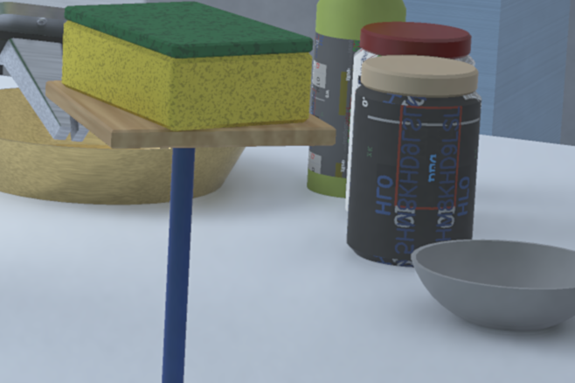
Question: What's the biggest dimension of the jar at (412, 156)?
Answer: Somewhere around 14.1 cm.

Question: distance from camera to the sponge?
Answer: Roughly 109.8 cm.

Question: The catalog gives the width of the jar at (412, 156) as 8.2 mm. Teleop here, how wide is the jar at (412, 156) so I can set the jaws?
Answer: 8.2 mm can't be right. It looks like about 8.2 cm.

